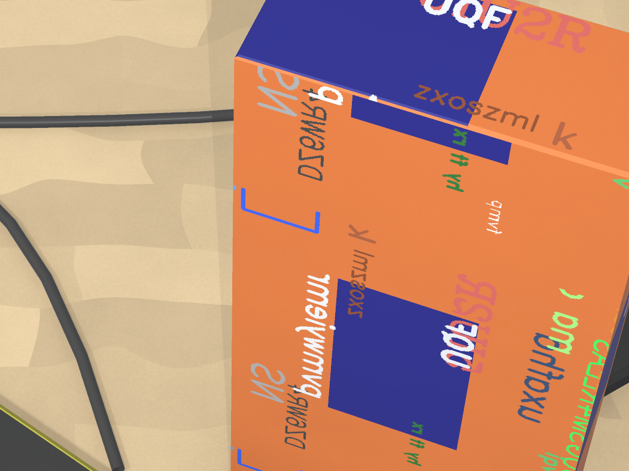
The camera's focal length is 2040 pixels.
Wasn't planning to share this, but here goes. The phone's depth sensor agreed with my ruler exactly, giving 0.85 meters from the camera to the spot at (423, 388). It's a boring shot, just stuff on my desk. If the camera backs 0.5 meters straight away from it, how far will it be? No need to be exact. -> Going by the figure you gave, it's 1.35 meters.
